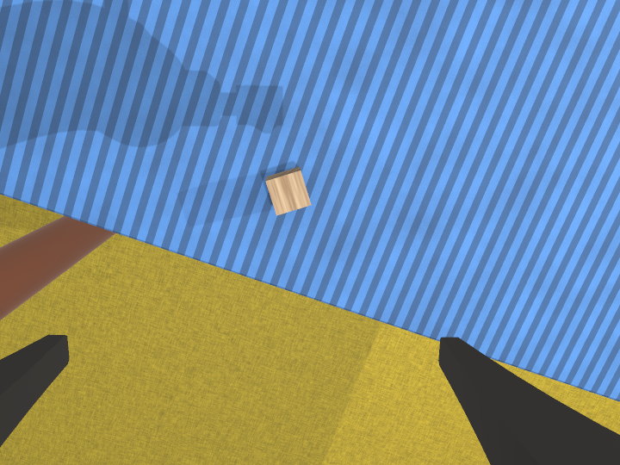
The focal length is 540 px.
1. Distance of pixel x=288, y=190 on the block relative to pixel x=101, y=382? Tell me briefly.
Around 114.8 centimeters, point to point.
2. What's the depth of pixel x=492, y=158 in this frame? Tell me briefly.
About 46 centimeters.
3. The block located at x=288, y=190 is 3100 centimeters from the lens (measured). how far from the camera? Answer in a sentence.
It looks closer to 42.8 centimeters, so I'd double-check that 3100 centimeters.
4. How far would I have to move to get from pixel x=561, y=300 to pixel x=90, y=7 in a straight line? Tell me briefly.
Around 47.2 centimeters, point to point.
